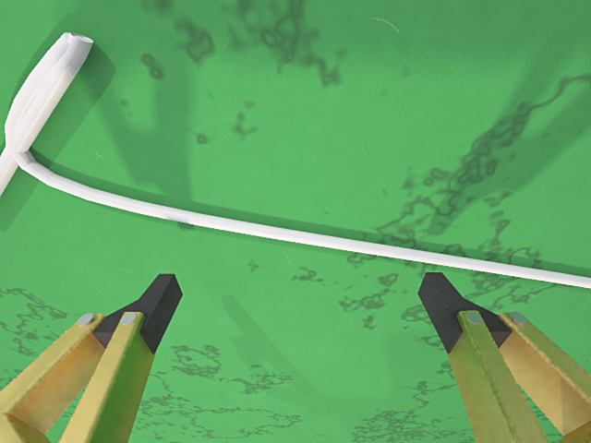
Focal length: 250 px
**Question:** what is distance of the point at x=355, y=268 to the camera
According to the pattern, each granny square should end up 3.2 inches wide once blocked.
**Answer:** Relative to the camera, the point at x=355, y=268 sits at a depth of 5.1 inches.

